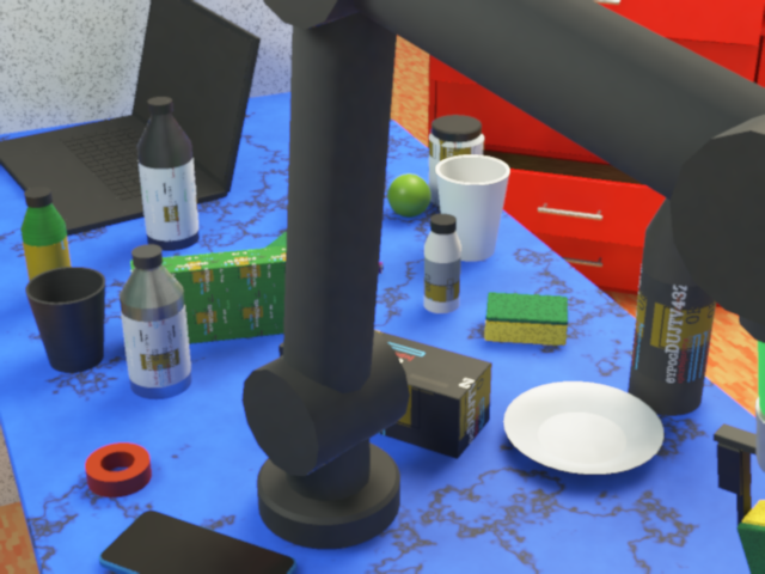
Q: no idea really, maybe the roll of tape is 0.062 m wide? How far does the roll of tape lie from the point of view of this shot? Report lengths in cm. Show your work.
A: Real size ~ 6.0 cm
Opposite edges: (85, 469), (151, 469)
Size in the image = 151 - 85 = 66 px
Focal length ~ 1210 px
Depth = focal length * real size / size in the image = 1210 * 6.0 / 66 = 110.0 cm
